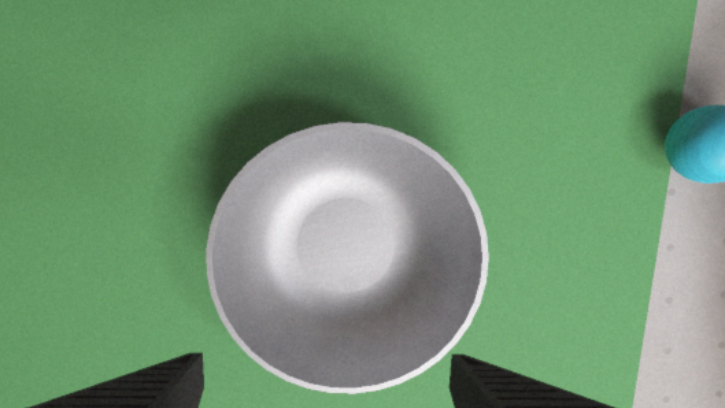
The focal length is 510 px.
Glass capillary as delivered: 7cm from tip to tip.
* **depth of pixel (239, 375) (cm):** 30
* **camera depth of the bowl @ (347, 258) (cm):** 29
